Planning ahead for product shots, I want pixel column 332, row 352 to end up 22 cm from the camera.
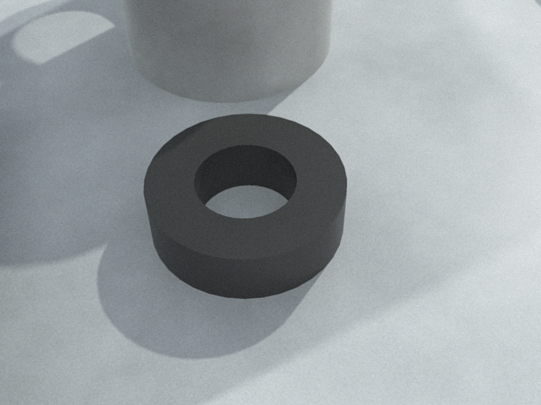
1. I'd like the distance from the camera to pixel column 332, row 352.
21.3 cm.
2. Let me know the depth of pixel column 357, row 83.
29.5 cm.
